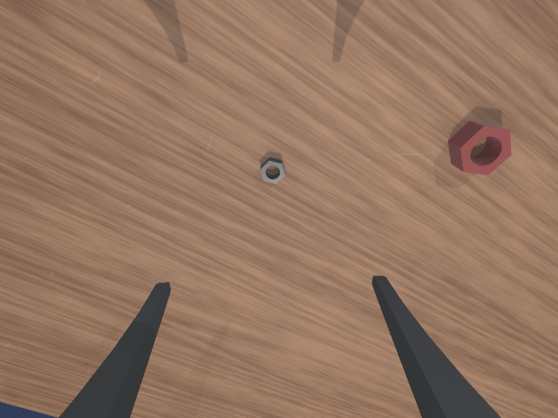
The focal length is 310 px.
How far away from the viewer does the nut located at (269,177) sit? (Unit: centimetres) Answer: 22.7
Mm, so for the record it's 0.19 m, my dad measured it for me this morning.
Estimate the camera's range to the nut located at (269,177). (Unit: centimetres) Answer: 19
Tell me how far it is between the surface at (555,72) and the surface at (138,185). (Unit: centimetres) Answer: 25
